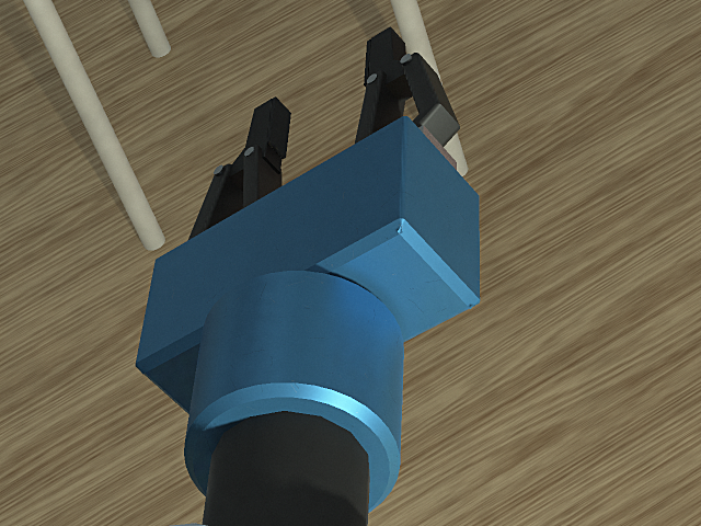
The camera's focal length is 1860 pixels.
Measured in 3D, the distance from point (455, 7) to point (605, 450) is 78.2 cm.
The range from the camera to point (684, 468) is 183.3 cm.
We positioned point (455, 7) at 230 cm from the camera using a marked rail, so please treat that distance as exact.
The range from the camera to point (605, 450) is 176.5 cm.
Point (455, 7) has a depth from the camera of 230 cm.
